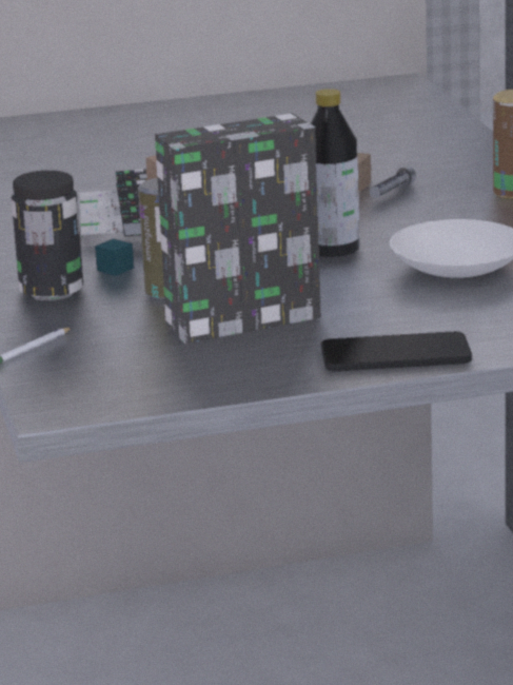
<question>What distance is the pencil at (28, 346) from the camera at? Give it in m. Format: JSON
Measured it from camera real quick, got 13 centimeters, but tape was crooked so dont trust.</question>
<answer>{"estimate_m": 2.38}</answer>
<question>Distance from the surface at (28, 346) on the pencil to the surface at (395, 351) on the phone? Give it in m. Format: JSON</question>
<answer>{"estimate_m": 0.4}</answer>
